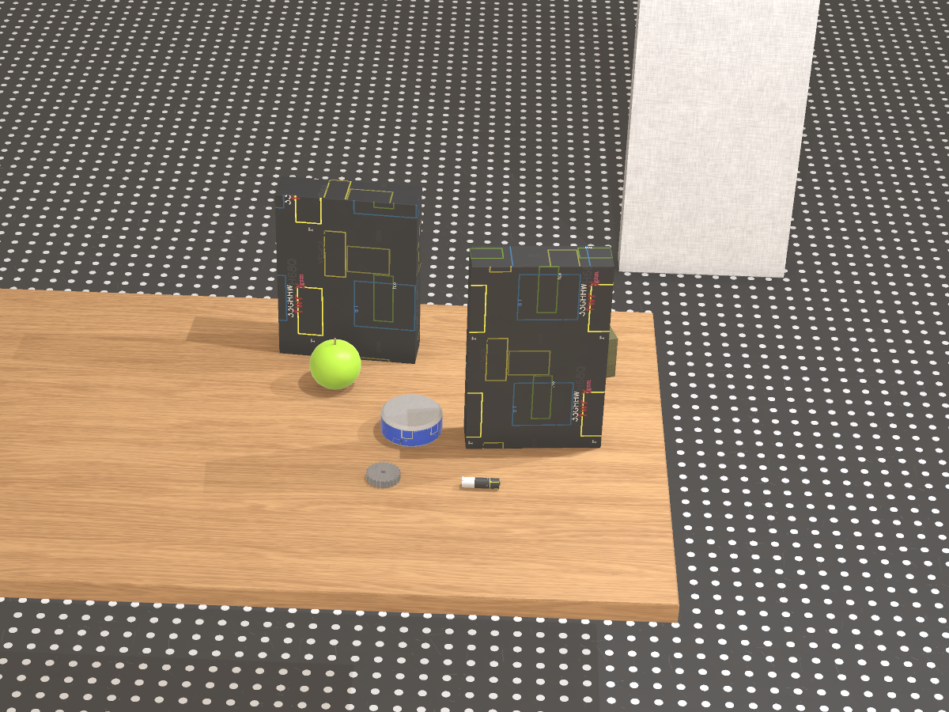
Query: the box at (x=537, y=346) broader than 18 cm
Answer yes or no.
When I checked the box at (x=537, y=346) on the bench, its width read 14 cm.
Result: no
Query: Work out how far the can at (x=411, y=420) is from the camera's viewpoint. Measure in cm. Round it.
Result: 207 cm
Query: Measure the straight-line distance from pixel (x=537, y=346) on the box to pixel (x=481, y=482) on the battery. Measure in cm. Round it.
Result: 15 cm
